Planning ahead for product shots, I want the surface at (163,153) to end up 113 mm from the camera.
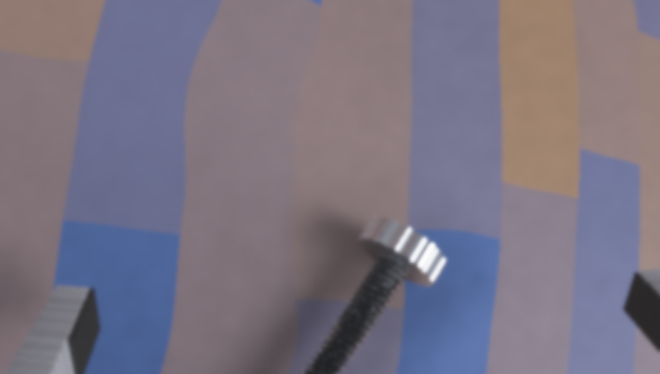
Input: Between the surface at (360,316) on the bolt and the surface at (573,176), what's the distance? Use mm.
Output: about 77 mm
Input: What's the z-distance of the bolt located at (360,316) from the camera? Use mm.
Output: about 125 mm
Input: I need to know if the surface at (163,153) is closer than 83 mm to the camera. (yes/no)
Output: no
